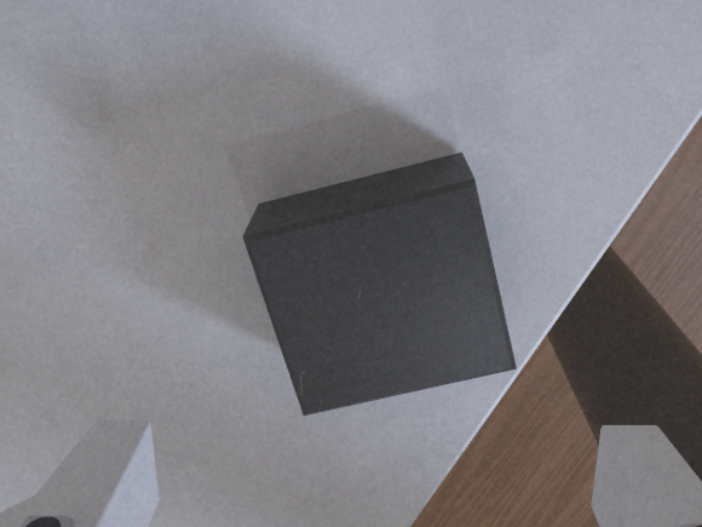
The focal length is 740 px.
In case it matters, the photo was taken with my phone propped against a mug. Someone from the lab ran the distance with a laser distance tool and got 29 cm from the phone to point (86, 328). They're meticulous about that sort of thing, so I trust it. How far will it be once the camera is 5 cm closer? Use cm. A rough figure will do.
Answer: 24
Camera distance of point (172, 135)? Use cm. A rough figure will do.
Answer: 26
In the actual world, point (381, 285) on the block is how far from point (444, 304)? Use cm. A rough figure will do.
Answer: 2
